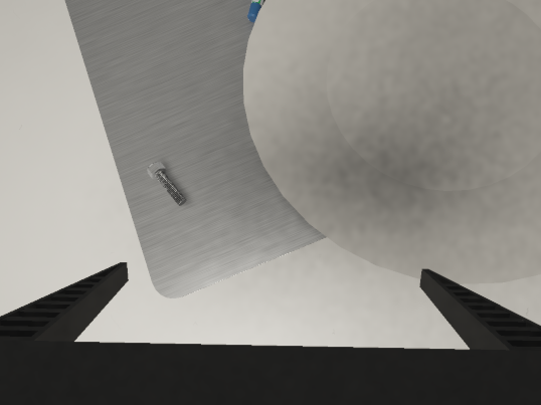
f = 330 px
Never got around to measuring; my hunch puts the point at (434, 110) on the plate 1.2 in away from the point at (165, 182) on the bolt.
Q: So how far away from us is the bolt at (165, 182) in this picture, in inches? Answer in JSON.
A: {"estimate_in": 8.1}
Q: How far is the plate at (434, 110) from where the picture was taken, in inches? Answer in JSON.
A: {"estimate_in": 7.8}
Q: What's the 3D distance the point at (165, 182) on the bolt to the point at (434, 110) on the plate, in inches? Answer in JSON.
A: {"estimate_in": 6.8}
